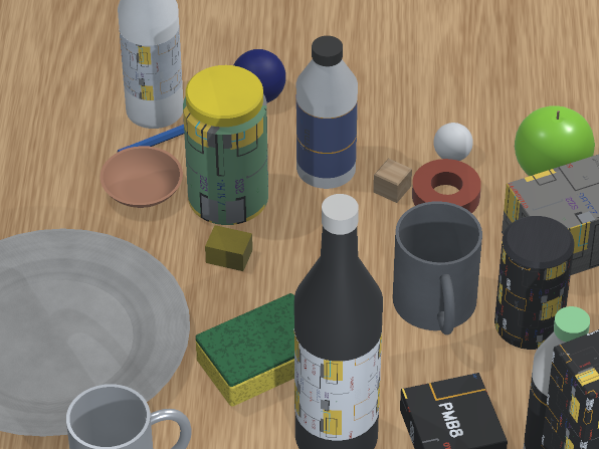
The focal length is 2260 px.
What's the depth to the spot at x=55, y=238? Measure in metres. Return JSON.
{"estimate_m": 2.21}
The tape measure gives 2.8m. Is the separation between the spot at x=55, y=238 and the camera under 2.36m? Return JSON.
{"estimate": false}
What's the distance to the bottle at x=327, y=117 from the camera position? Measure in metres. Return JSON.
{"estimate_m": 2.79}
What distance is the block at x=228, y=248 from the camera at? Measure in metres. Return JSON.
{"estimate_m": 2.77}
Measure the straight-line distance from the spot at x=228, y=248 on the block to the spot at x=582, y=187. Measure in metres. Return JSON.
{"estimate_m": 0.44}
